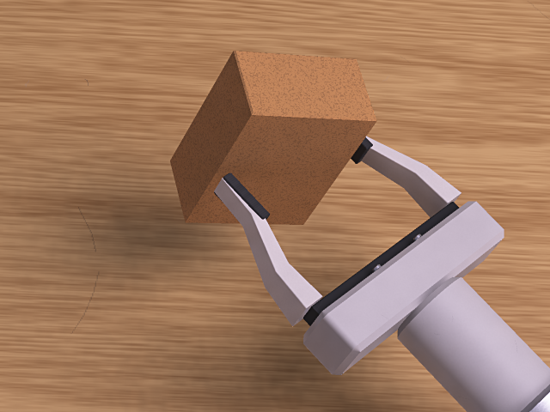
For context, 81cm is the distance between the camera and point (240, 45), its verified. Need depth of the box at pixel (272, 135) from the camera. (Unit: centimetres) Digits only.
64
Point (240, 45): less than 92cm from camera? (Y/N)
Y
